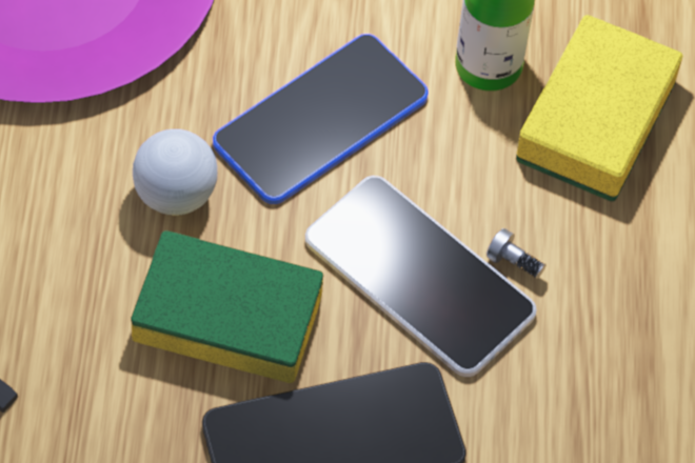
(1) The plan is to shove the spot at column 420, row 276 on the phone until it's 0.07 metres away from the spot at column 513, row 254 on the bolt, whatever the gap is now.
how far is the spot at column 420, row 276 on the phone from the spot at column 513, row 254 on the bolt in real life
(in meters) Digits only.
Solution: 0.06
